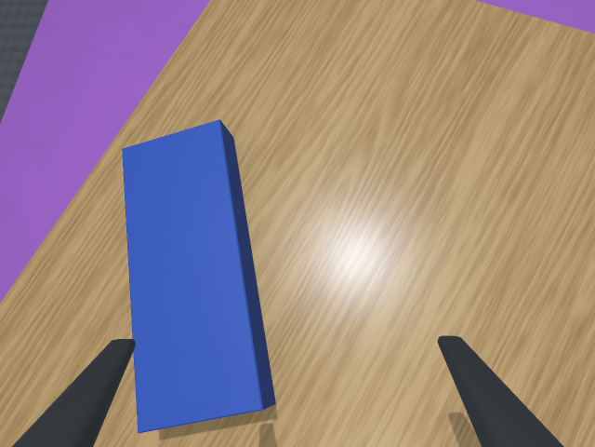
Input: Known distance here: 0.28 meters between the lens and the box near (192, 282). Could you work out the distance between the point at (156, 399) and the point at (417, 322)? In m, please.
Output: 0.176 meters
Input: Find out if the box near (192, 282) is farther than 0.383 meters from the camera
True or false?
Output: false
